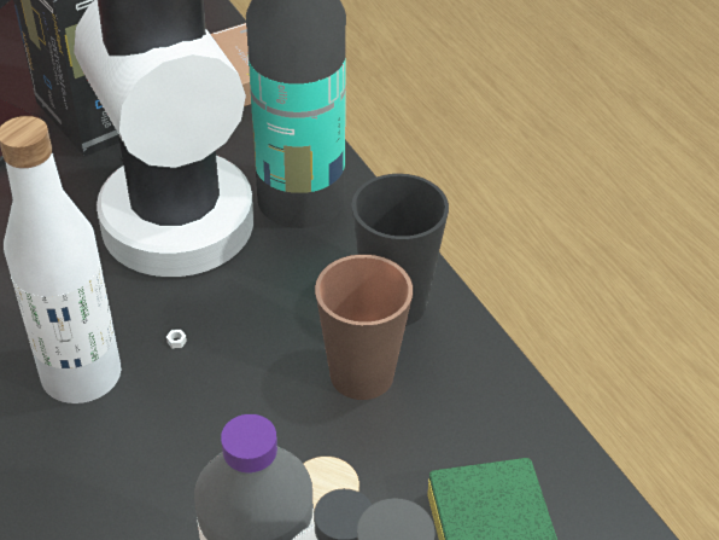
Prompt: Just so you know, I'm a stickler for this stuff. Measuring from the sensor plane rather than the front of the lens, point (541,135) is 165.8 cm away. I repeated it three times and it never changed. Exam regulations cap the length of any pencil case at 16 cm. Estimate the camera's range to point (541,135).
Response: Depth: 165.8 cm.

